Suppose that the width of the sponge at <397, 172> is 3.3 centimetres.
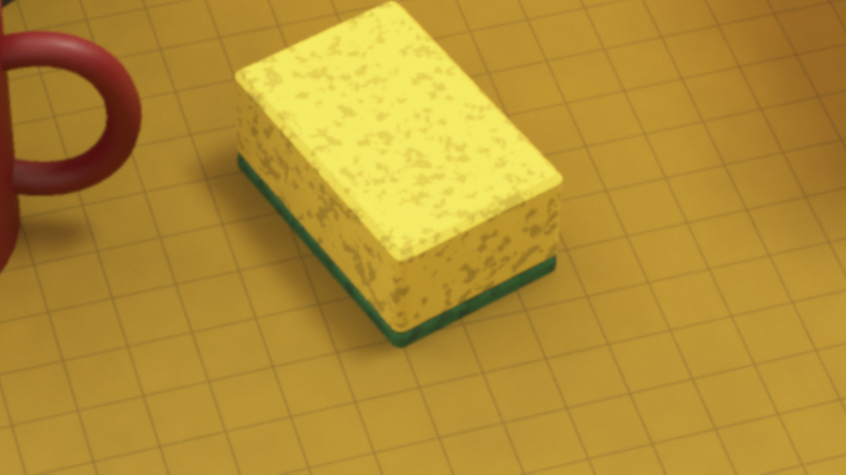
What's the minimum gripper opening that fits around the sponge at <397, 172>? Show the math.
Actual size = 3.3 cm (your figure)
There's nothing to calculate: the width is 3.3 cm.
